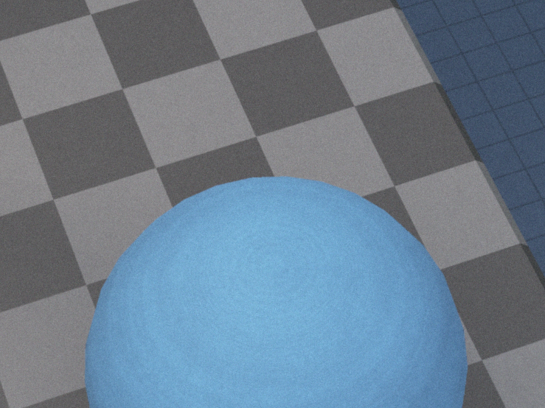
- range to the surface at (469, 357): 0.395 meters
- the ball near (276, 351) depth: 0.323 meters
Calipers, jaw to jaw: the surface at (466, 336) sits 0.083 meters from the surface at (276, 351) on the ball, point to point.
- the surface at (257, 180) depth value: 0.349 meters
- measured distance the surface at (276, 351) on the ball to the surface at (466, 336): 0.083 meters
